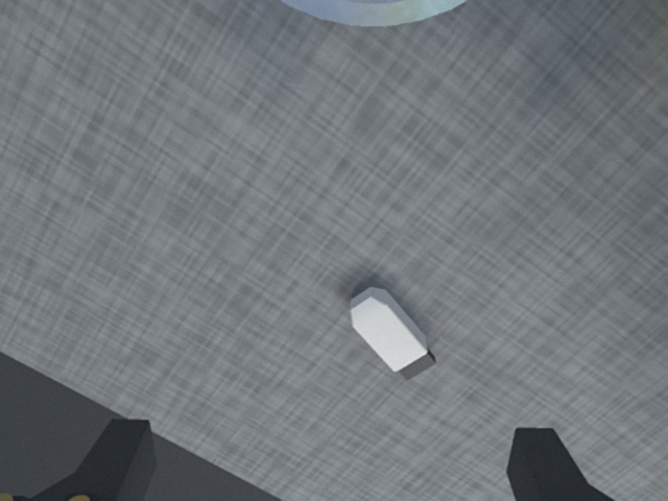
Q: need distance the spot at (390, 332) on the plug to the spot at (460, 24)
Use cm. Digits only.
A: 12.8
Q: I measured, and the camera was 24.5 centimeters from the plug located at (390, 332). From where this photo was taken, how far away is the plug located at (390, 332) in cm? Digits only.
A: 24.5
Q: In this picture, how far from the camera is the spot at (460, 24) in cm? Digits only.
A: 20.3
